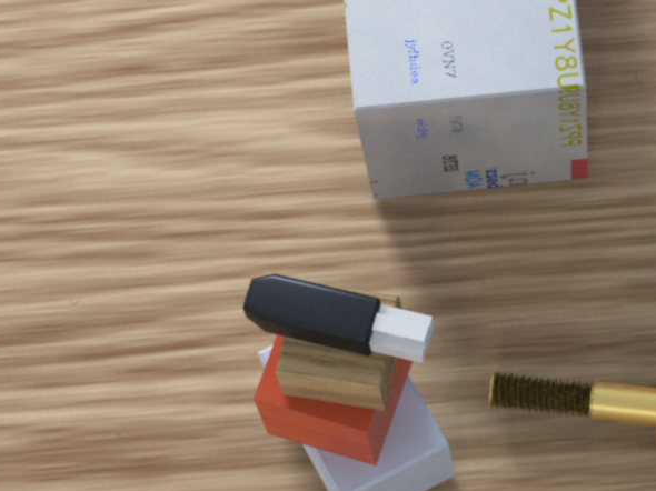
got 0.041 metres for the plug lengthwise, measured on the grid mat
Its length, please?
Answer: 0.041 metres.
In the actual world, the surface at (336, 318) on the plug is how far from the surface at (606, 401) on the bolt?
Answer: About 0.089 metres.
